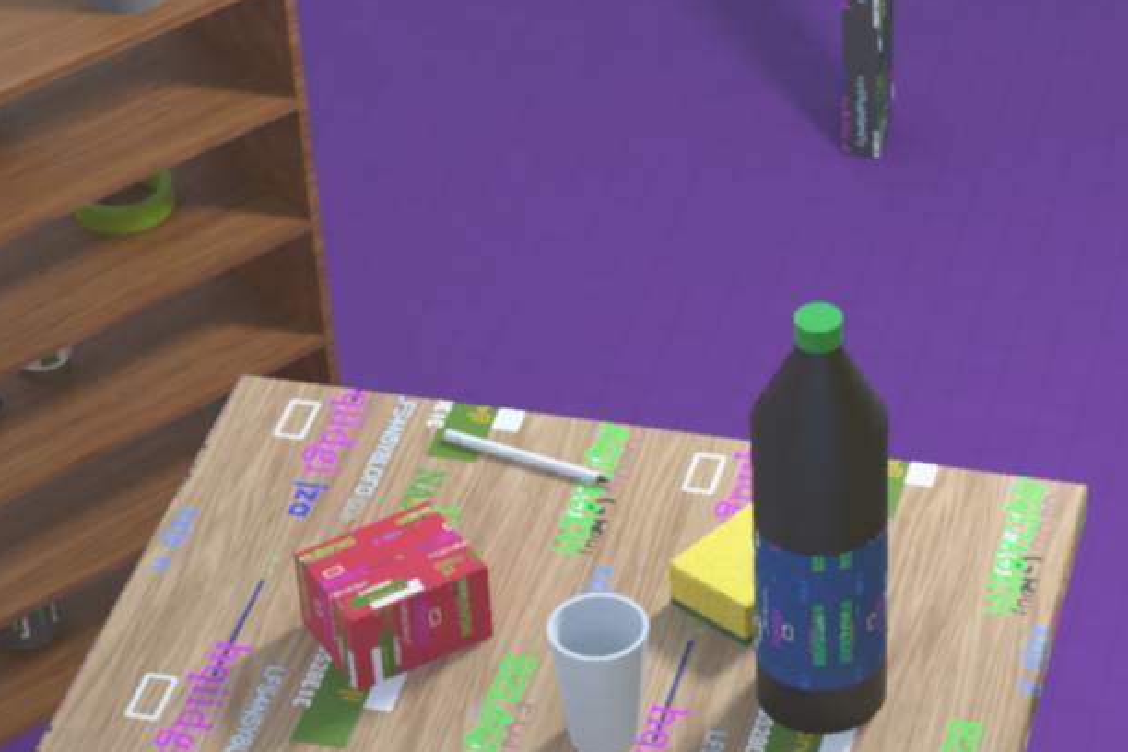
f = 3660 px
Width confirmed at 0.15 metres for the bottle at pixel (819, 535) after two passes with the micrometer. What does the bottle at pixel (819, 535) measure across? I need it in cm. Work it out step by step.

Actual span = 15.0 cm (from the question)
No estimate is needed, so the answer is 15.0 cm.
